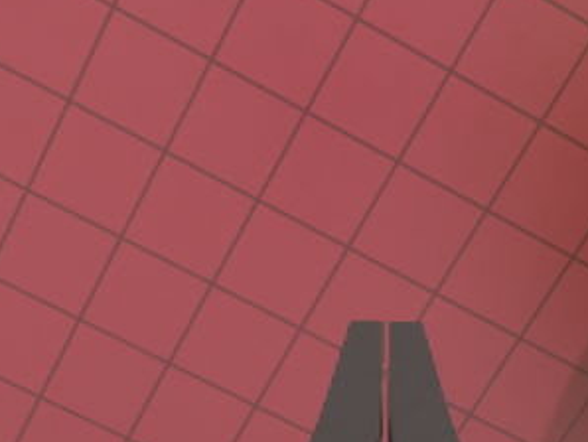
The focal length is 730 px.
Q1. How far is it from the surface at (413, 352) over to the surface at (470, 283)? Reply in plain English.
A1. Straight-line distance, the surface at (413, 352) to the surface at (470, 283): 7 centimeters.

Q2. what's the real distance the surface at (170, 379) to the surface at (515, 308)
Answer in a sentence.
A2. A string stretched from the surface at (170, 379) to the surface at (515, 308) would measure 8.1 centimeters.

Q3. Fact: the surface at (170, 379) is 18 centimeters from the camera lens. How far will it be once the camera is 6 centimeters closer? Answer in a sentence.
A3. That would be 12 centimeters.

